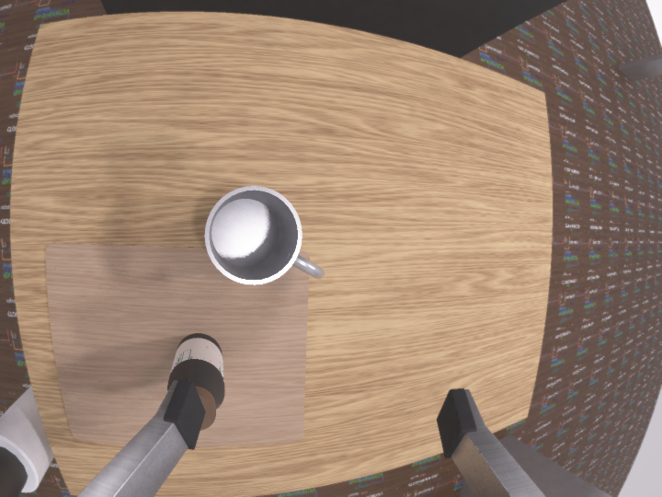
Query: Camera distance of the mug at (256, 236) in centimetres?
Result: 31.4 centimeters
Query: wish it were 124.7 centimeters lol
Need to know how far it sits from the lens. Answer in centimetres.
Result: 31.4 centimeters
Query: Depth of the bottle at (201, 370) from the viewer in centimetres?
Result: 23 centimeters
